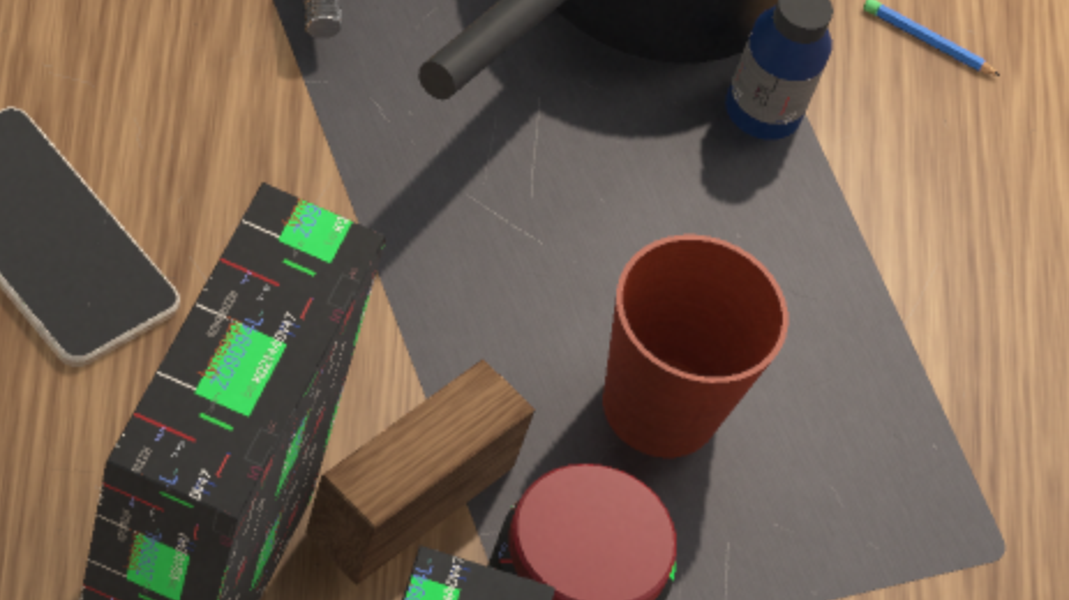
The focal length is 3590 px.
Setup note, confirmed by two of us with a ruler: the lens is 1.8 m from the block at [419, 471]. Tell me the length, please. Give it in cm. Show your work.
Depth ≈ 180.0 cm (from the question)
Edge pixels: (318, 545), (518, 395)
Apparent size = √((518 - 318)² + (545 - 395)²) = 250 px
Real size = depth · apparent size / focal length = 180.0 · 250 / 3590 = 12.5 cm
